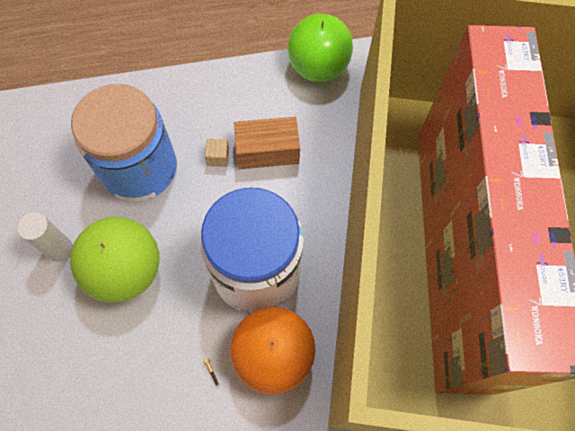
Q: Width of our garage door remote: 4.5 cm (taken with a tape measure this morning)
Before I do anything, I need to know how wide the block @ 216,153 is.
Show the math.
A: Depth: about 59.5 cm
Edge pixels: (205, 152), (228, 153)
Size in the image = sqrt((228 - 205)^2 + (153 - 152)^2) = 23 px
Focal length: about 550 px
Physical size = depth * size in the image / focal length = 59.5 * 23 / 550 = 2.5 cm
